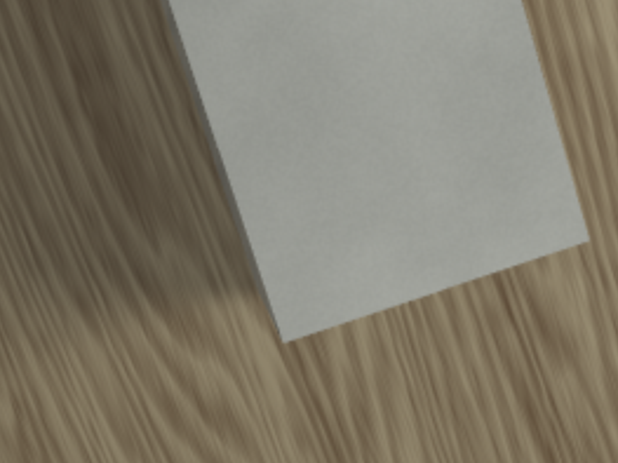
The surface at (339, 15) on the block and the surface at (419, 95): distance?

2.1 centimetres

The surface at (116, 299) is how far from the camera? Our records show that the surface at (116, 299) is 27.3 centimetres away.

27.3 centimetres

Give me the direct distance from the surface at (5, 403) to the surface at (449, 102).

13.7 centimetres

